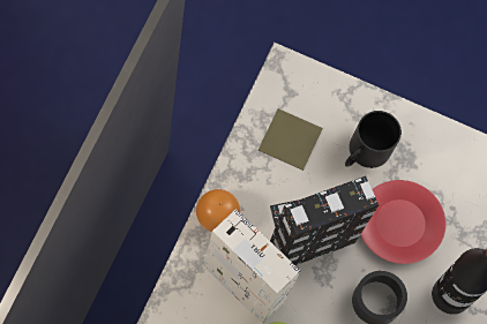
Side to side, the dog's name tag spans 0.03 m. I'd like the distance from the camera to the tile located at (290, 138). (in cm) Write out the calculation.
Real size ≈ 9.2 cm
Opposite edges: (268, 129), (311, 148)
Size in pixels = √((311 − 268)² + (148 − 129)²) = 47 px
Focal length ≈ 1290 px
Distance from the camera = focal length × real size ÷ size in pixels = 1290 × 9.2 ÷ 47 = 252.5 cm
